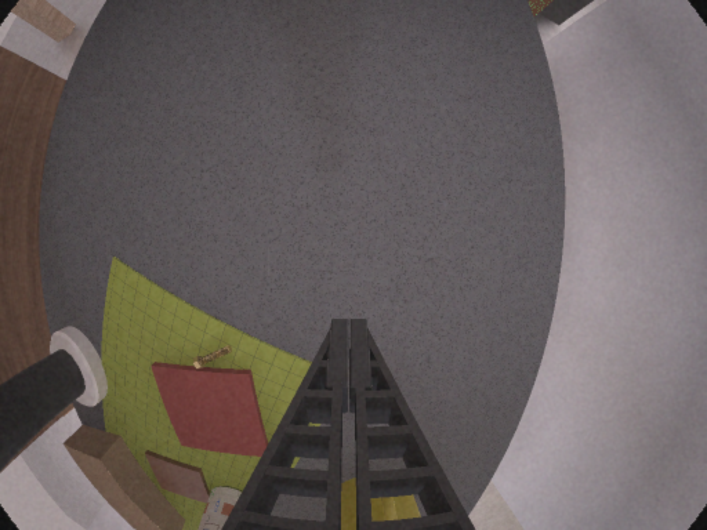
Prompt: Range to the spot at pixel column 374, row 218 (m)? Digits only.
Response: 0.183

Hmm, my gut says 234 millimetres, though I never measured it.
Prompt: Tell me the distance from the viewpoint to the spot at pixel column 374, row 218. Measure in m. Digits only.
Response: 0.183

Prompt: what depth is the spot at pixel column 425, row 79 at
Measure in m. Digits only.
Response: 0.172

